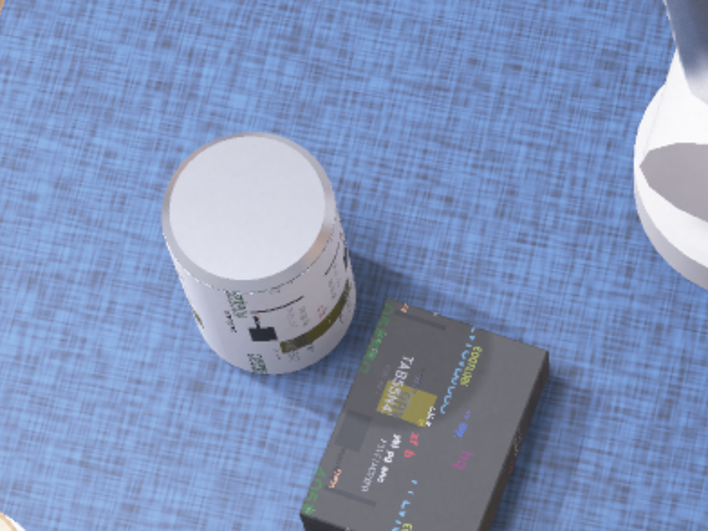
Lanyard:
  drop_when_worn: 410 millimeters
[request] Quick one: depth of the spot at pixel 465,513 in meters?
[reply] 1.3 m
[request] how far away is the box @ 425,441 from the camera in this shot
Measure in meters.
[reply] 1.31 m
